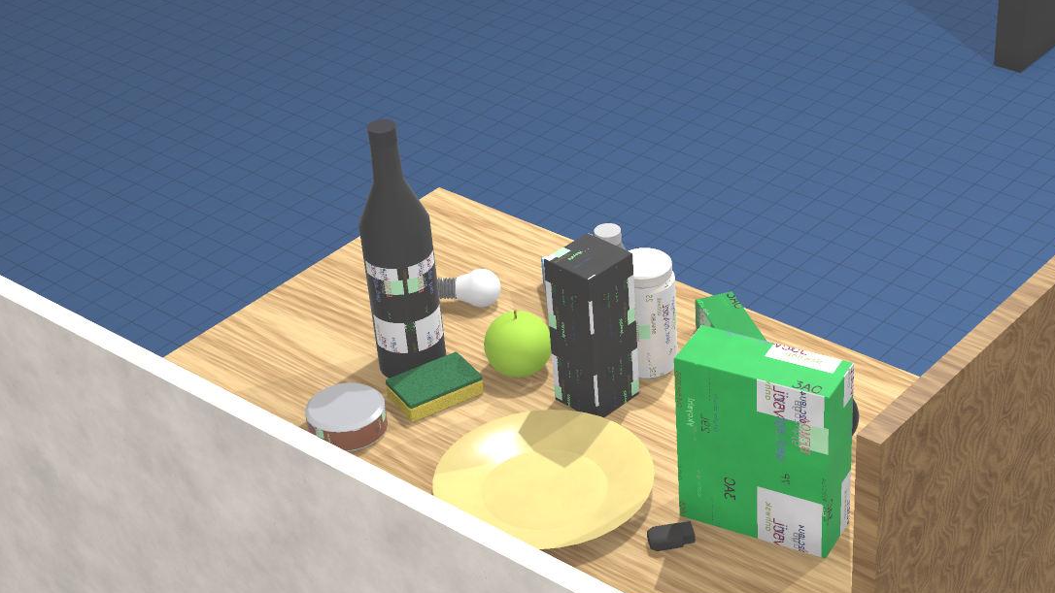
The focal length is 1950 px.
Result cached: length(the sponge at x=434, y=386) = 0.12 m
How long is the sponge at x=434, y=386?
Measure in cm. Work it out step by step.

Actual size = 12.0 cm (as stated)
There's nothing to calculate: the length is 12.0 cm.
